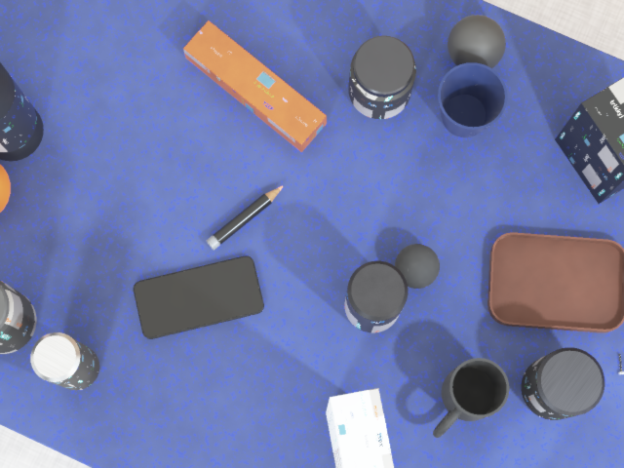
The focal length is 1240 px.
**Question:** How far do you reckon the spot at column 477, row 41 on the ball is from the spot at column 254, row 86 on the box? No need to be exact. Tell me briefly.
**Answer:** 1 ft or so.

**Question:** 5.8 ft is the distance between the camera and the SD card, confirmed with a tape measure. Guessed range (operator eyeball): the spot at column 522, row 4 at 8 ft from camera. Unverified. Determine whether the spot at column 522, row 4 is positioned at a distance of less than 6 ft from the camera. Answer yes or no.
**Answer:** No

